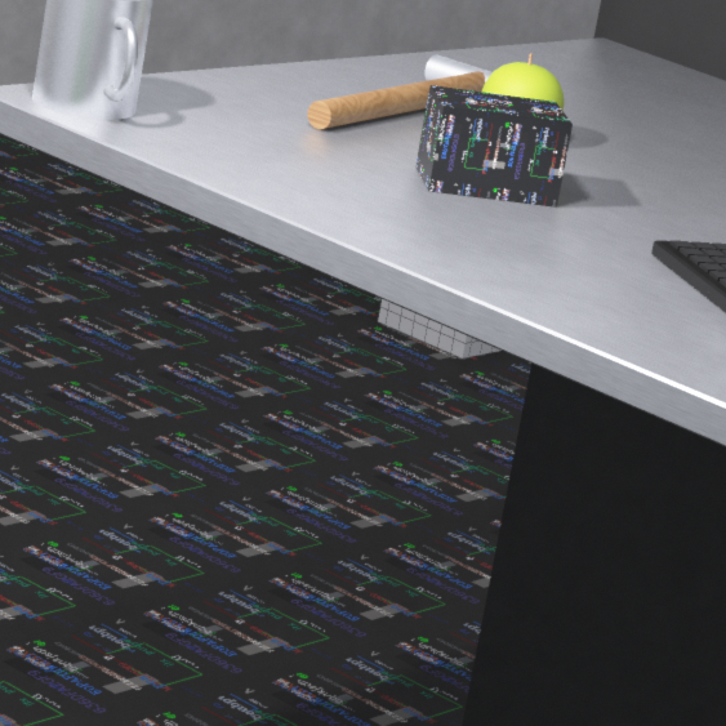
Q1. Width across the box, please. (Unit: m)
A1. approx. 0.12 m

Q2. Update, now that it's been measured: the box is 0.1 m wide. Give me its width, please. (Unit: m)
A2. 0.1 m

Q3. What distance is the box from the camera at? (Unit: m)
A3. approx. 2.21 m

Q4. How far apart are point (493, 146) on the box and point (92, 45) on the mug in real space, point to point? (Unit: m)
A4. approx. 0.28 m

